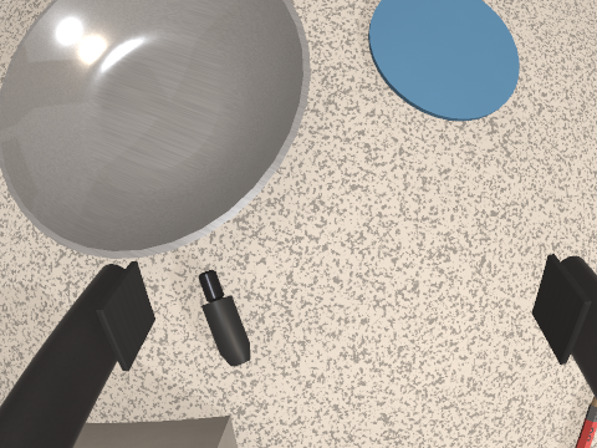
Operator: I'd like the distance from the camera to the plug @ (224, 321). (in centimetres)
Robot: 17.6
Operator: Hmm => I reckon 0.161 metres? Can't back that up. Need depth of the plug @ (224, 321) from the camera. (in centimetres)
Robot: 17.6
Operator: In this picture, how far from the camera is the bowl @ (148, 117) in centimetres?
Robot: 19.5
